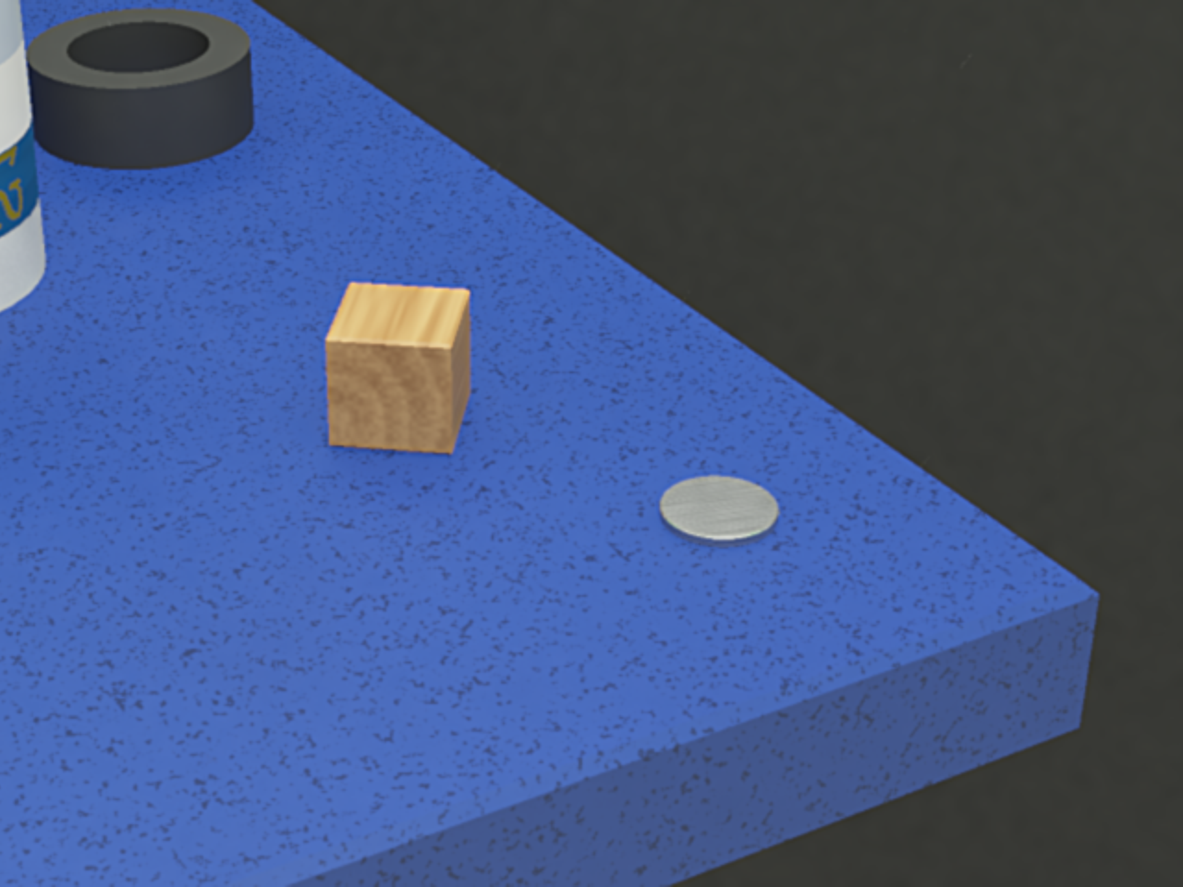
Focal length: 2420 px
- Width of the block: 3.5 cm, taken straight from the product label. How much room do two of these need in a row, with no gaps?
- That would be 7 cm.
